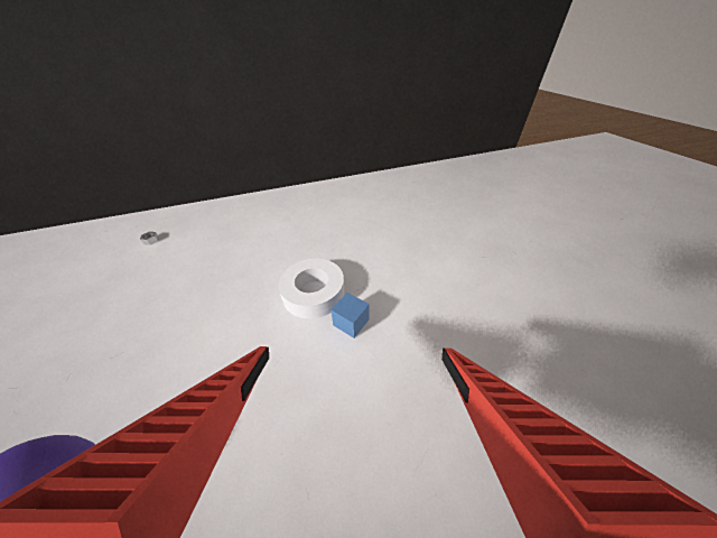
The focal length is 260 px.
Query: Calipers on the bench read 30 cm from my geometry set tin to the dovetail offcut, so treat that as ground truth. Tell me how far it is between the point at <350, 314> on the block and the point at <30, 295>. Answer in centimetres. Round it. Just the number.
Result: 33
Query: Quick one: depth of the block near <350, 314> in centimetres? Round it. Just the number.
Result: 21
